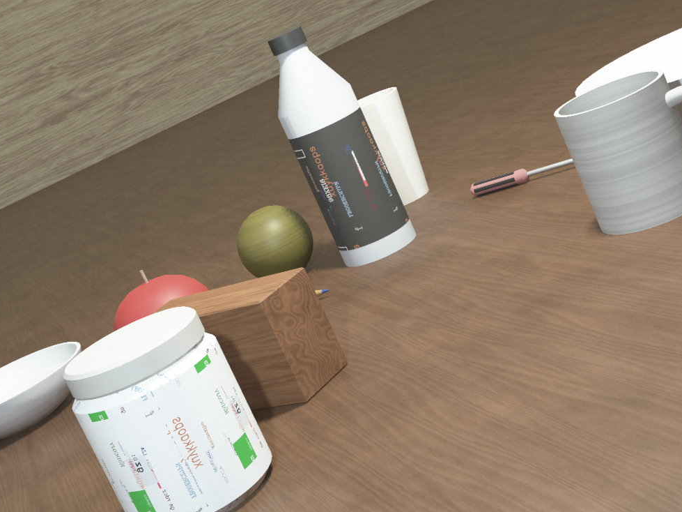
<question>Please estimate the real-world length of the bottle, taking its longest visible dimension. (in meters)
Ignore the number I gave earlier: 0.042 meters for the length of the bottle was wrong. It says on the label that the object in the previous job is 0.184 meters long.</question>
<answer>0.198 meters</answer>
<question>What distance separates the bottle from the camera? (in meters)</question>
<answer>0.971 meters</answer>
